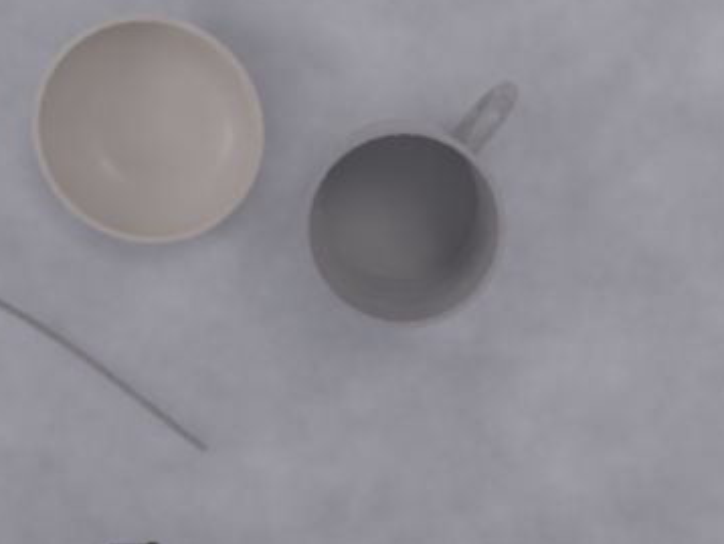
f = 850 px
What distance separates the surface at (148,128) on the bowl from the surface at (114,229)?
5.4 centimetres.
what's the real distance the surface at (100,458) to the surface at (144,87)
19.9 centimetres.
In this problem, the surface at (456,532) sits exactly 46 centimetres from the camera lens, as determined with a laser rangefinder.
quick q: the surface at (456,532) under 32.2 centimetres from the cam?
Nope.
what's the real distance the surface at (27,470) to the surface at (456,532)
22.3 centimetres.
